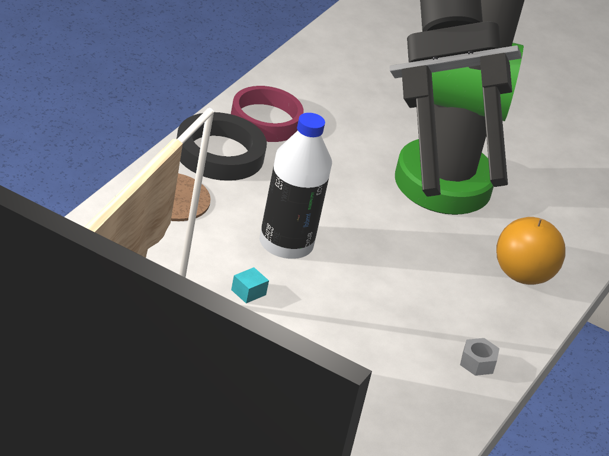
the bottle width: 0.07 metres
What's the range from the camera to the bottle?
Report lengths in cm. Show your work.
Real size = 7.0 cm (given)
Opposite edges: (271, 179), (325, 191)
Apparent size = sqrt((325 - 271)**2 + (191 - 179)**2) = 55 px
Focal length ~ 1880 px
Depth = focal length * real size / apparent size = 1880 * 7.0 / 55 = 239.3 cm
